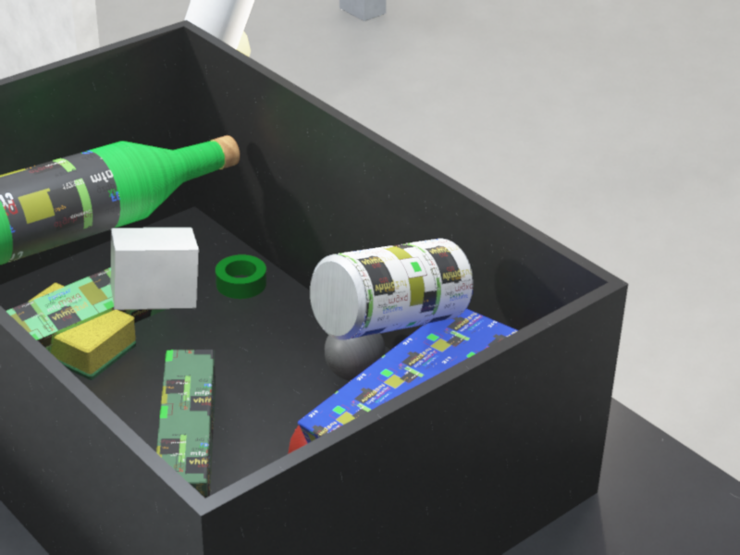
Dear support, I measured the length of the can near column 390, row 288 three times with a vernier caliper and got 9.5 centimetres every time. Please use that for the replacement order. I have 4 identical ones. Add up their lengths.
38 centimetres

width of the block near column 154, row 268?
roughly 5.6 centimetres

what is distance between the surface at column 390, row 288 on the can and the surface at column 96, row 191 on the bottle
roughly 25.1 centimetres

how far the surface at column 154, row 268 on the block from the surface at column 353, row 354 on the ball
roughly 14.4 centimetres

